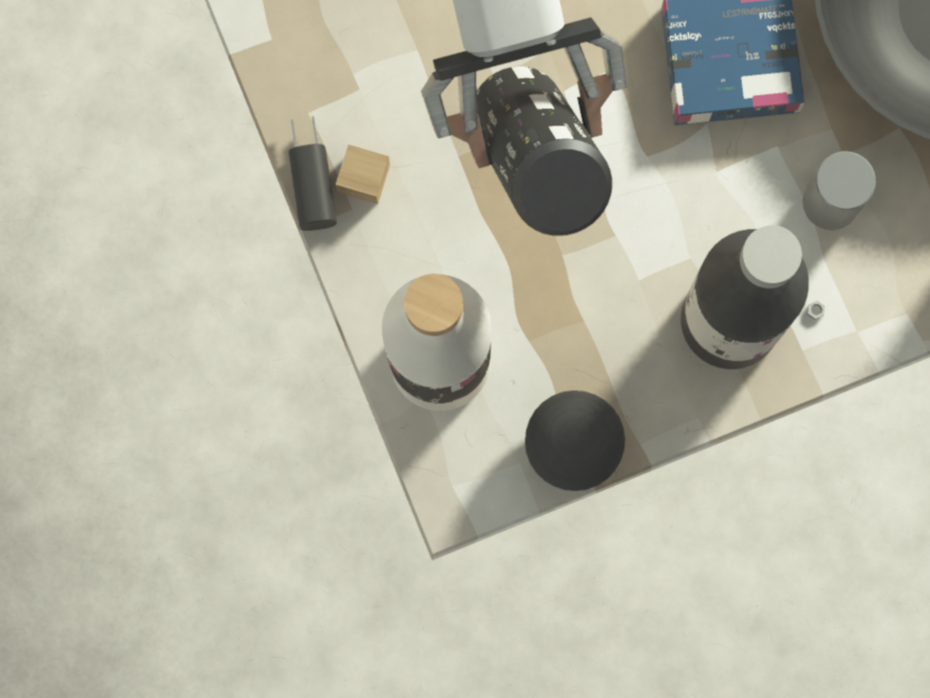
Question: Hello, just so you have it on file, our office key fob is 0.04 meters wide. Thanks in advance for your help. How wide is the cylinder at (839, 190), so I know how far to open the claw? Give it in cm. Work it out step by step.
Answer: Depth ≈ 154.8 cm
Opposite edges: (814, 175), (863, 205)
Size in the image = √((863 - 814)² + (205 - 175)²) = 57 px
Focal length ≈ 2690 px
Actual size = depth · size in the image / focal length = 154.8 · 57 / 2690 = 3.3 cm
